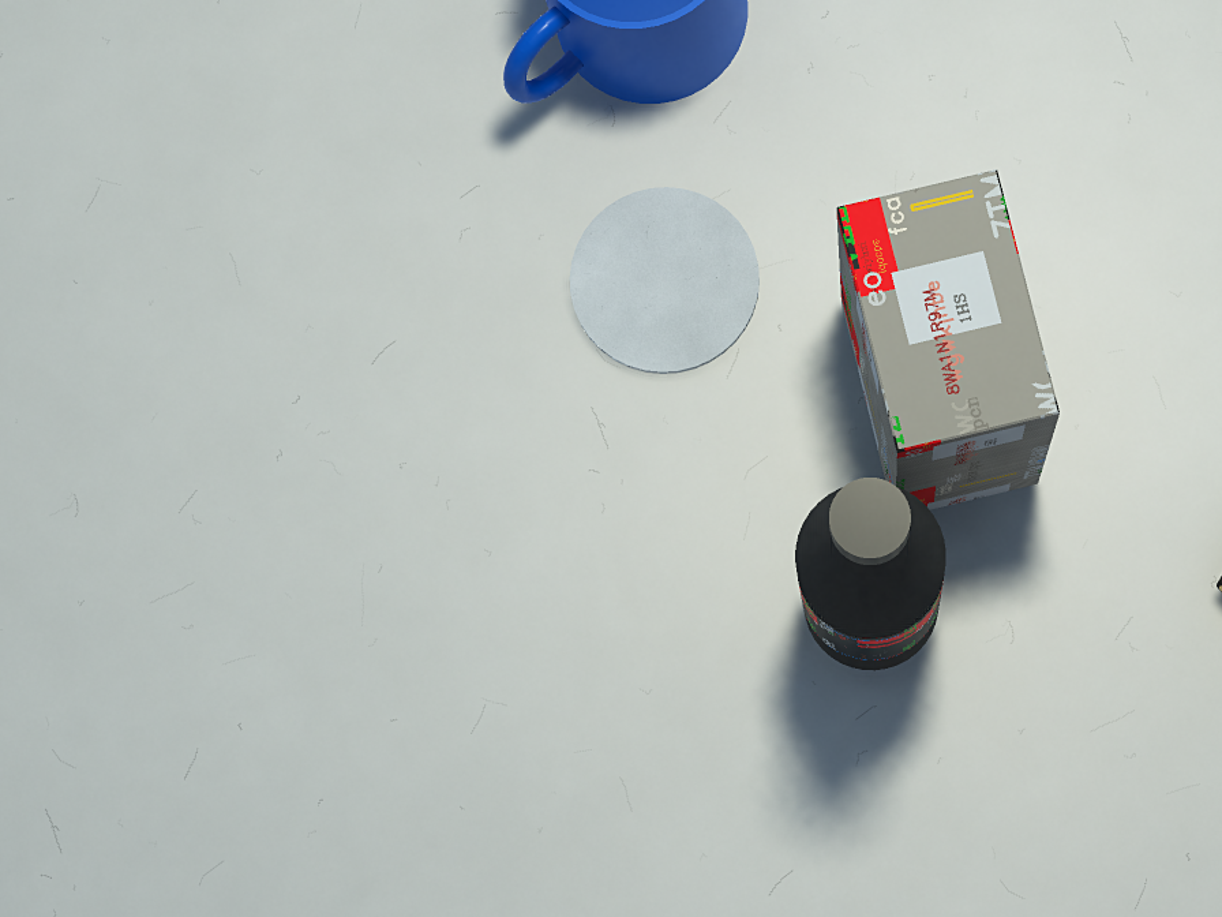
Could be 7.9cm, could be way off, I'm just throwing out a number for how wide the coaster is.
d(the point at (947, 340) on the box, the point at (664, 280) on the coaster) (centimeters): 20.8
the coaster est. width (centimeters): 8.5
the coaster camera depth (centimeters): 130
